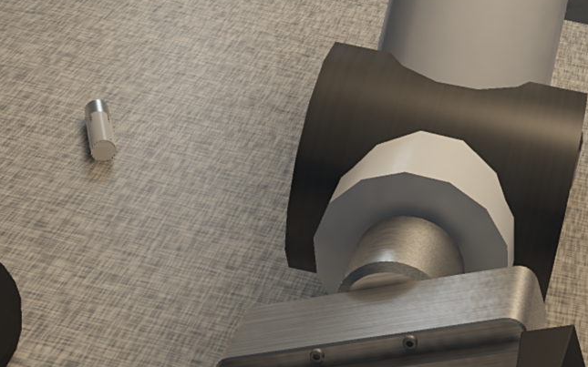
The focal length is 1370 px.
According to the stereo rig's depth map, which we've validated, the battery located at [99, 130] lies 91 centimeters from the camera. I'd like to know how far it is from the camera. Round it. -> 91 centimeters.
